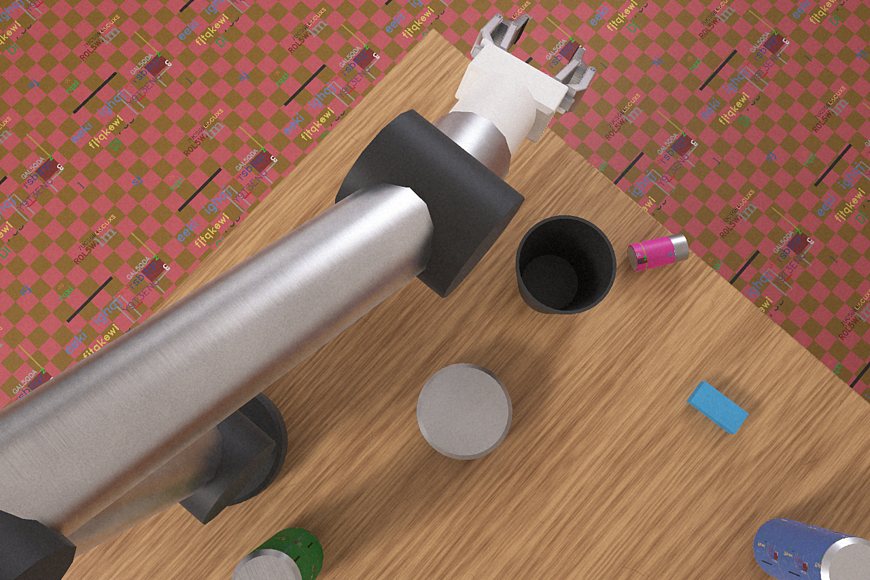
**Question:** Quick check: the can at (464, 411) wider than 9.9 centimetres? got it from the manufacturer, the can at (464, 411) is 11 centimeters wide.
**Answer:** Yes

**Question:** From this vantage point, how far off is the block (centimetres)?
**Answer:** 96.8 centimetres

